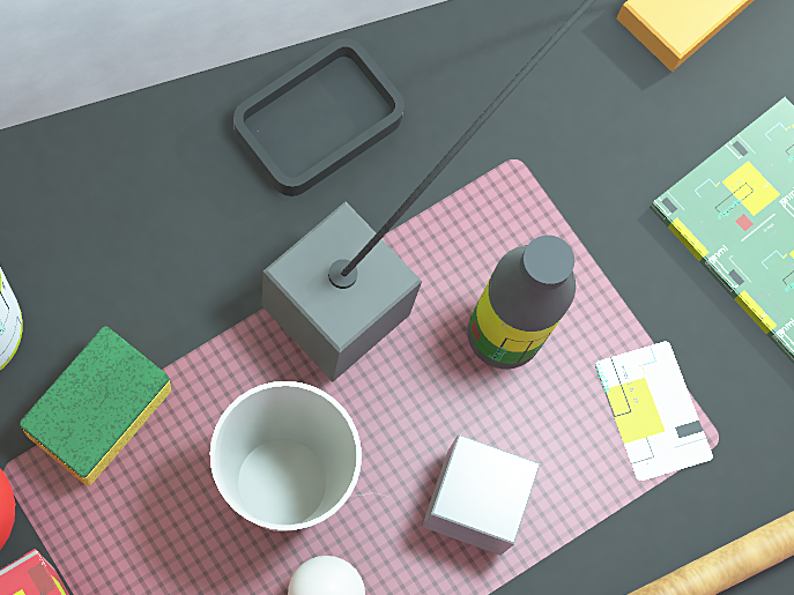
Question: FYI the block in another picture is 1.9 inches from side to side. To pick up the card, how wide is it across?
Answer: about 2.1 inches

